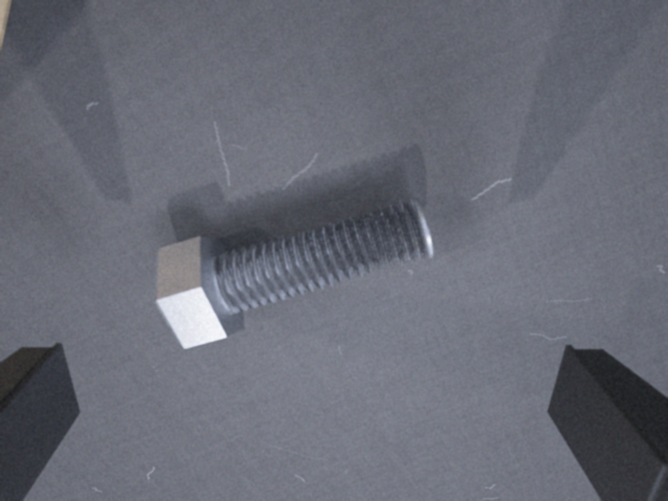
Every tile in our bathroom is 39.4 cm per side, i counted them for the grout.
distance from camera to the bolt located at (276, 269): 10.9 cm
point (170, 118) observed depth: 11 cm
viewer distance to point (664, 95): 11.2 cm
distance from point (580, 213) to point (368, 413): 9.1 cm
